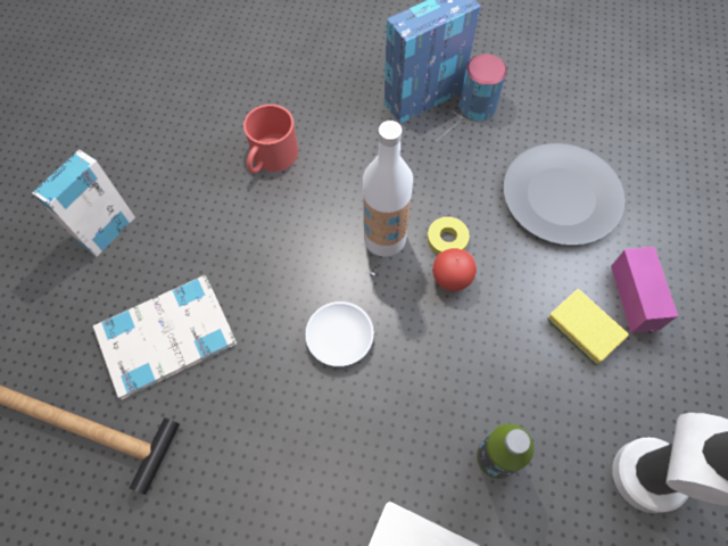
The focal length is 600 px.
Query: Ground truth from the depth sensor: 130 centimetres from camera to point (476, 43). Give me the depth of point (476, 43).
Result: 130 centimetres.
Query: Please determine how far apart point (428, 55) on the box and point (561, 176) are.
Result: 34.2 centimetres.
